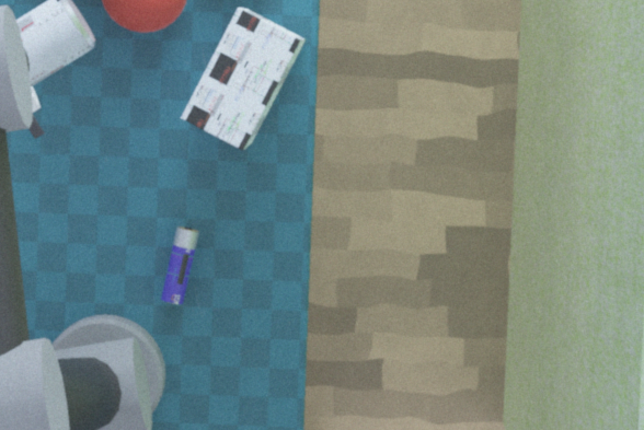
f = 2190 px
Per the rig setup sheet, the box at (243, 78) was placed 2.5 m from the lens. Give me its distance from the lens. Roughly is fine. 2.5 m
